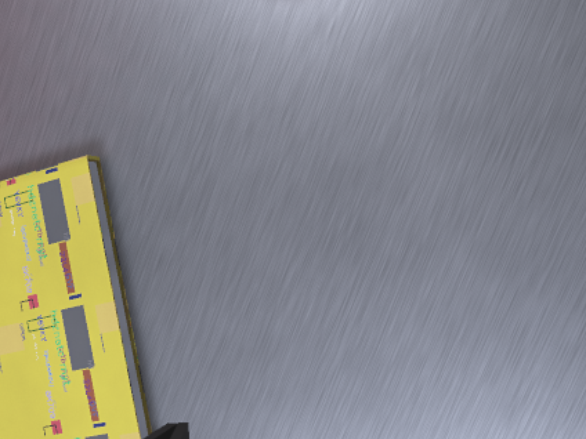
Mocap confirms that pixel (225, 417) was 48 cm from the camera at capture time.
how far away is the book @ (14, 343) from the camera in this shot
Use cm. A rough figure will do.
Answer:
52 cm
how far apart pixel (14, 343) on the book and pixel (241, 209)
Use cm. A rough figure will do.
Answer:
16 cm
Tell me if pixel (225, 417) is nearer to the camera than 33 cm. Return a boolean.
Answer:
false
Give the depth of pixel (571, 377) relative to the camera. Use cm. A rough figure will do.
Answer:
41 cm
